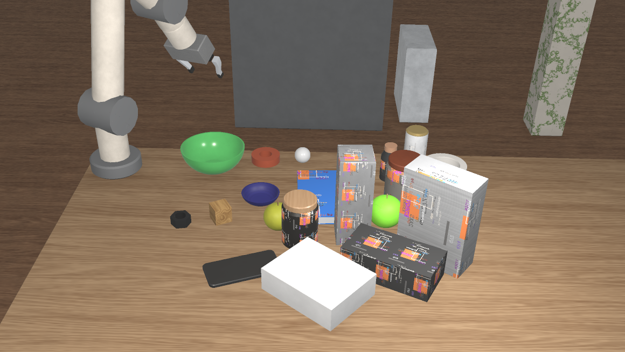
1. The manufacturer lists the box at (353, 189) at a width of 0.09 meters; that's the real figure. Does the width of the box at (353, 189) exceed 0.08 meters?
yes
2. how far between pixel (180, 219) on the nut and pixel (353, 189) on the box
0.46 meters
